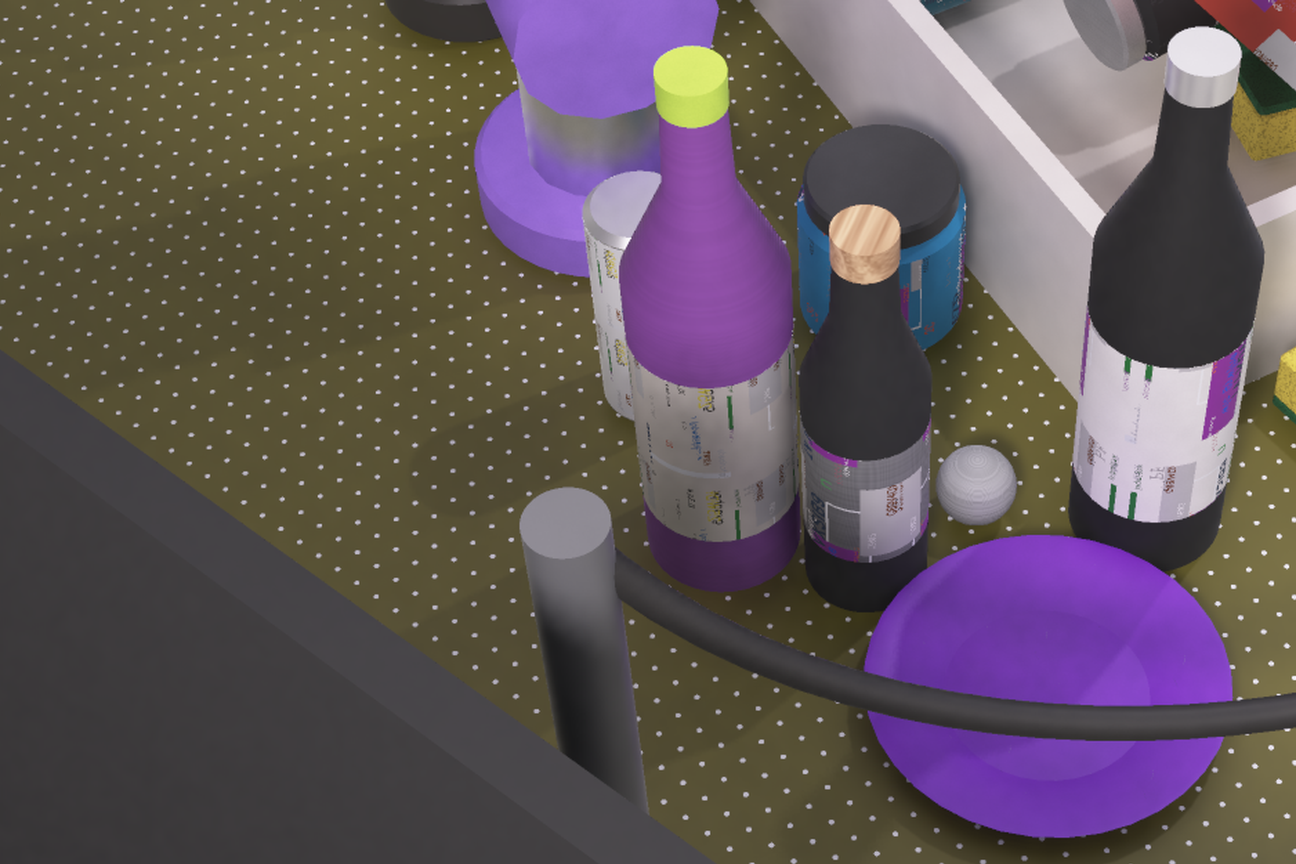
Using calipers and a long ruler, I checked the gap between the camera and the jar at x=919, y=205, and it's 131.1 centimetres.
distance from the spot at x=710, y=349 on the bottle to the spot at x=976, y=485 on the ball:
18.9 centimetres.
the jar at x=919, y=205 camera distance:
131.1 centimetres.
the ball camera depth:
128 centimetres.
